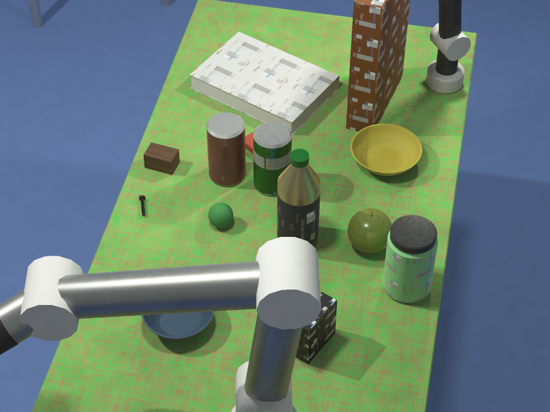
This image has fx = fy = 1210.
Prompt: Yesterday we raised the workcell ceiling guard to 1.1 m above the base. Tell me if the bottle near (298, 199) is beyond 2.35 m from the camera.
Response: No

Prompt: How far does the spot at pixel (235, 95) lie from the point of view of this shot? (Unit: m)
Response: 2.25 m

